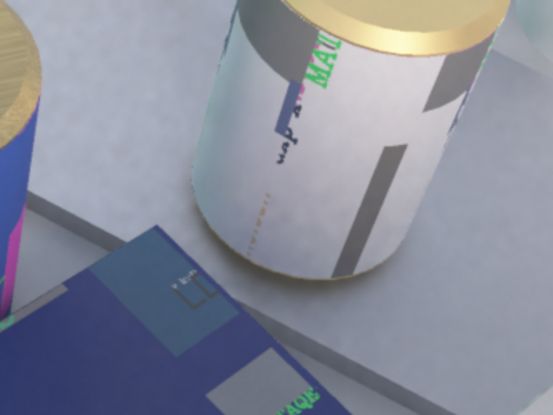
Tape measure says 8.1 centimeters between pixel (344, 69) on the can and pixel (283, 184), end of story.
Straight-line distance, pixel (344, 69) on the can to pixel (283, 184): 8.1 centimeters.
